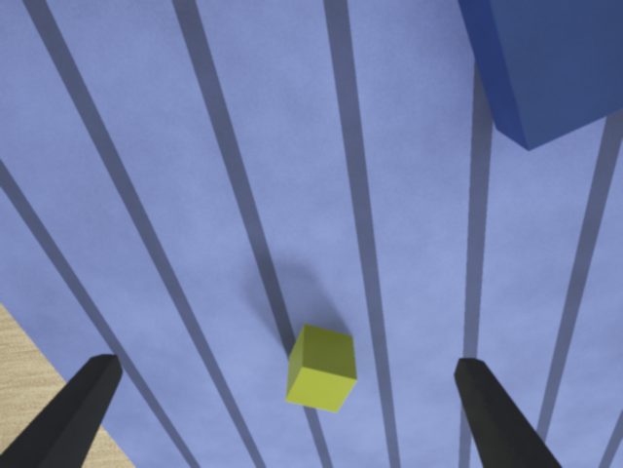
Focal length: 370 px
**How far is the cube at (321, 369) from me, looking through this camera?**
6.1in

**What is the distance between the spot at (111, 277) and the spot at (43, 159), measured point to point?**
2.1in

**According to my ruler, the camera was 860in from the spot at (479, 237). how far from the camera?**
Roughly 5.8in. The 860in figure must have the wrong number or unit.

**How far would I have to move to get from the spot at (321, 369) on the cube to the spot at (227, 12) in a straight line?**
5.3in

